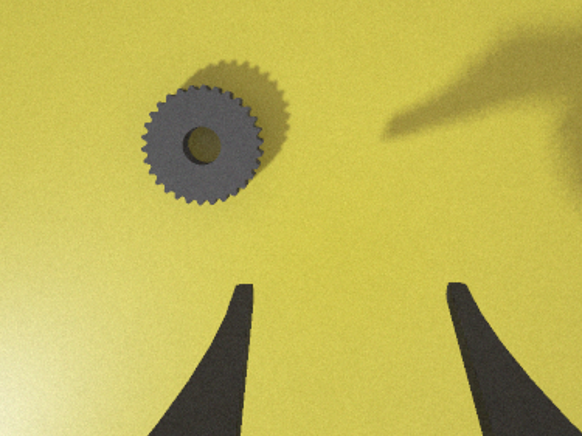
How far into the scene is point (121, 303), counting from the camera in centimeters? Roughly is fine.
19 centimeters
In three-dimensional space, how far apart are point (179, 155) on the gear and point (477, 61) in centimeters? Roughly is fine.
10 centimeters
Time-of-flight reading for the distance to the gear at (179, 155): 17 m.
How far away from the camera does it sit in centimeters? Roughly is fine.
I think there's been a mix-up: it looks like 17 centimeters, not 17 m.
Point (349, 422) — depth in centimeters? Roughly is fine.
20 centimeters
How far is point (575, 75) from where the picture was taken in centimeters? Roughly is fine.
18 centimeters
